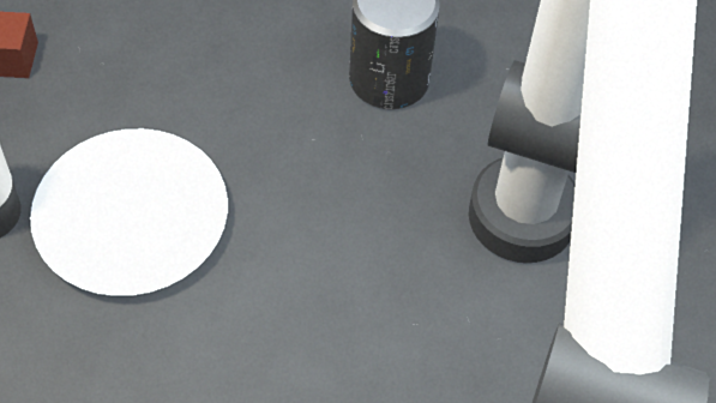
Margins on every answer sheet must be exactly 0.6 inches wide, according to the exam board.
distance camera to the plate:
40.7 inches.
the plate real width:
6.4 inches.
